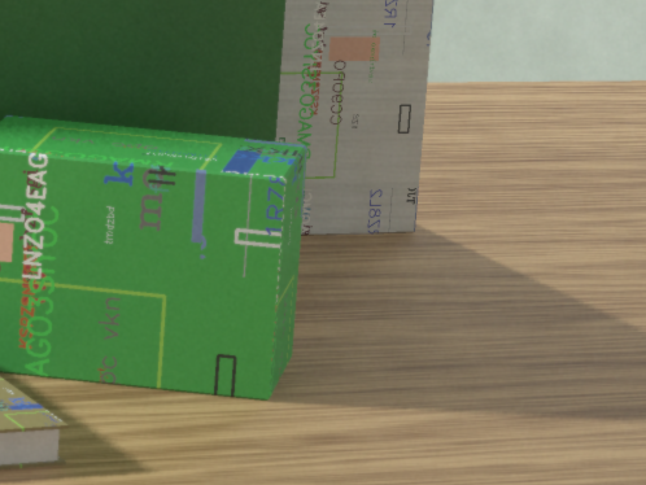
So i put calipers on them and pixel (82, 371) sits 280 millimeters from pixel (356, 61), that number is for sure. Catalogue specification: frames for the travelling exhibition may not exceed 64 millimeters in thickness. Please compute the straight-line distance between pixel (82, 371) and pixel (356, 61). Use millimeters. 280 millimeters
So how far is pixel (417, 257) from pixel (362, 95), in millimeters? It comes to 73 millimeters.
